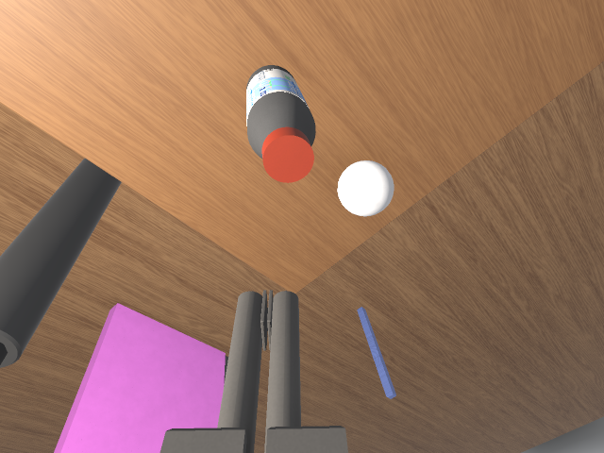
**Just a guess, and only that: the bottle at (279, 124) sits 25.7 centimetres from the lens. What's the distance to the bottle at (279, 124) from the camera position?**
21.2 centimetres.

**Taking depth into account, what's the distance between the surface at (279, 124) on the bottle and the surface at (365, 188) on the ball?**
14.3 centimetres.

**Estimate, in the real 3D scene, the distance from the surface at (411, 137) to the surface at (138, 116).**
26.6 centimetres.

